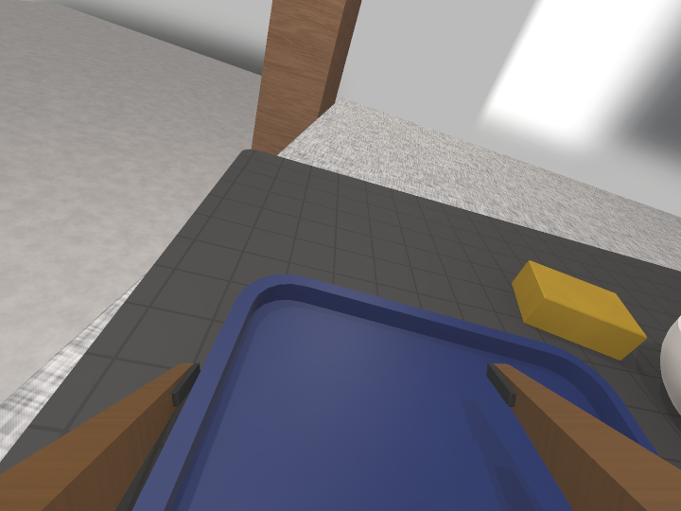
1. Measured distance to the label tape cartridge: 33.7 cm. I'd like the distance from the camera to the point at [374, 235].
27.5 cm
